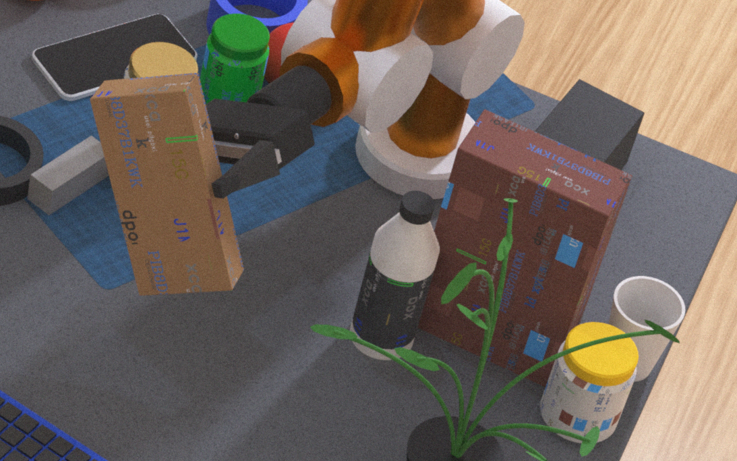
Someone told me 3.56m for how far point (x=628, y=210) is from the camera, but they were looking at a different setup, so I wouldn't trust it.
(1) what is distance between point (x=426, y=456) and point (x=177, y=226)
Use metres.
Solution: ~0.29m
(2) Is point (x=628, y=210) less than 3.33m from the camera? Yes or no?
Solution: yes
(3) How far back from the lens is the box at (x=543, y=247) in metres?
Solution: The camera is 2.33m from the box at (x=543, y=247).
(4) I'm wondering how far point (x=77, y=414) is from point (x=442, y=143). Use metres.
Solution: roughly 0.49m
